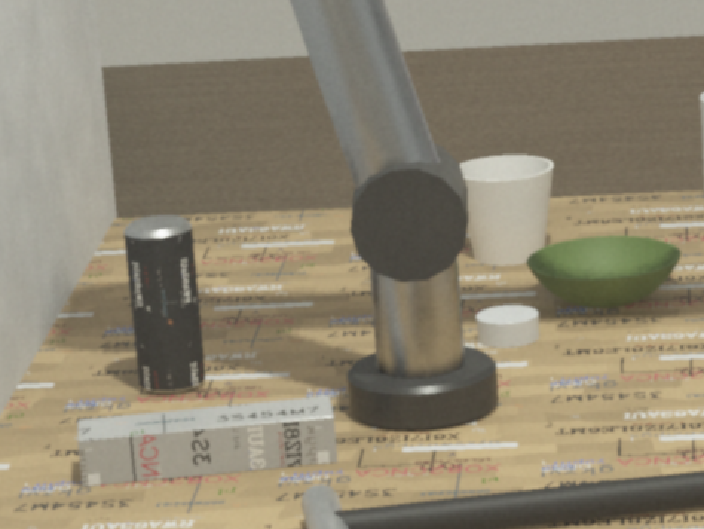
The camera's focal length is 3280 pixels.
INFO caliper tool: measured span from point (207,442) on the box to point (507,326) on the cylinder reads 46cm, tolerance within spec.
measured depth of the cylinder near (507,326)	355cm
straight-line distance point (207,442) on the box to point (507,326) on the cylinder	46cm
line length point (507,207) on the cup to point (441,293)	53cm
